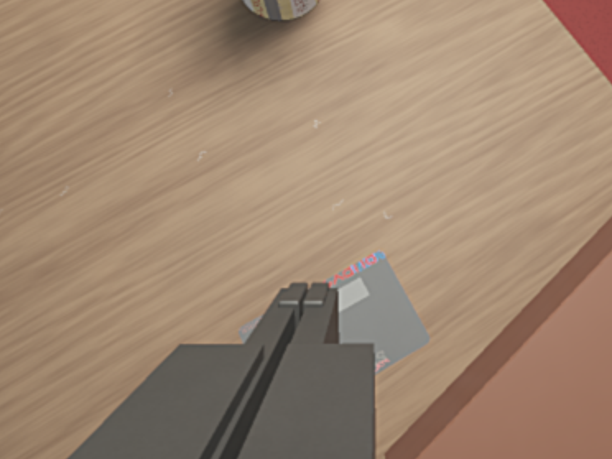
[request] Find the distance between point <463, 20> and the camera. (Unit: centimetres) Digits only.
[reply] 27.9
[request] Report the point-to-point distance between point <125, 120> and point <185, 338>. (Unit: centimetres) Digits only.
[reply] 12.7
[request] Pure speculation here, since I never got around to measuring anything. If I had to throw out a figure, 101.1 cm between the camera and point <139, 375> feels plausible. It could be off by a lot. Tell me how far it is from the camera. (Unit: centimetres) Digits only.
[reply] 26.8
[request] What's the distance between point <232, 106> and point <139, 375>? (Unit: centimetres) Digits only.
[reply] 15.1
